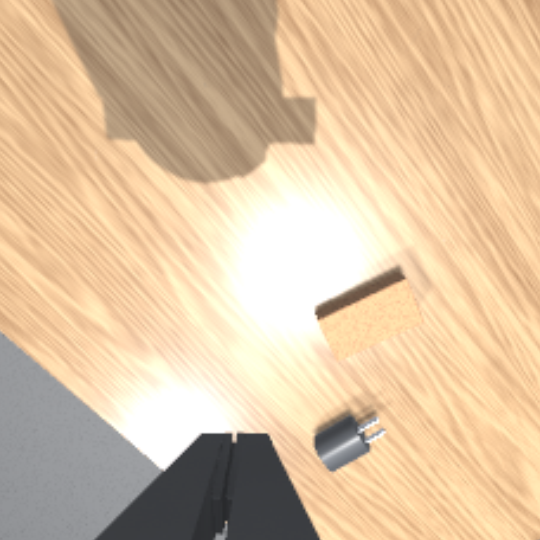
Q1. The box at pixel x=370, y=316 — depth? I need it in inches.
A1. Approx. 12.8 inches.

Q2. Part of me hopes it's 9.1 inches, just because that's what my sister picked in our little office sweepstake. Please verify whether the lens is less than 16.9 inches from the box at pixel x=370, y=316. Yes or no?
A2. Yes.

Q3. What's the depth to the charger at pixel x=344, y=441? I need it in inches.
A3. Approx. 13.3 inches.

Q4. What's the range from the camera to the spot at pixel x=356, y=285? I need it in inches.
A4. Approx. 13.7 inches.

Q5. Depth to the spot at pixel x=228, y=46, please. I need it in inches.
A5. Approx. 12.9 inches.

